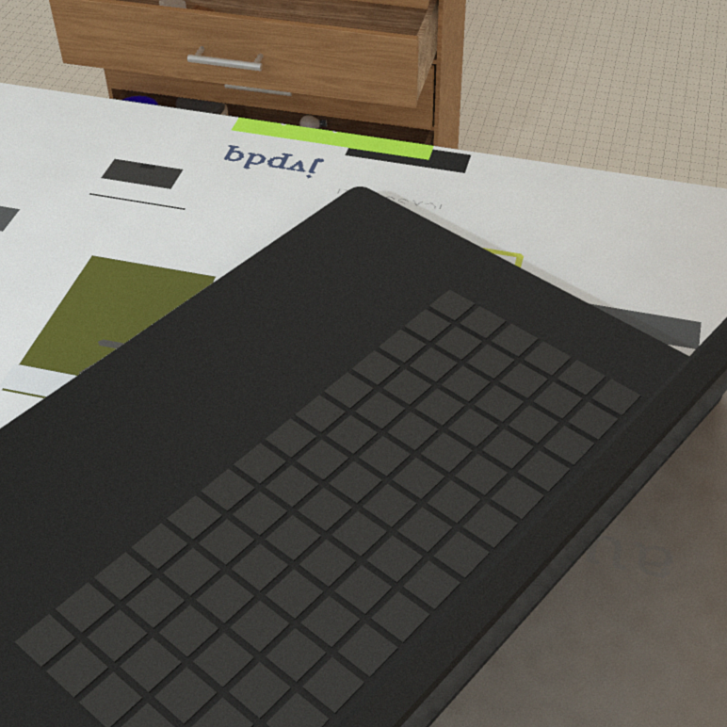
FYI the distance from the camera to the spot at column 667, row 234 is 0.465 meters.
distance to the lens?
Depth: 0.465 meters.
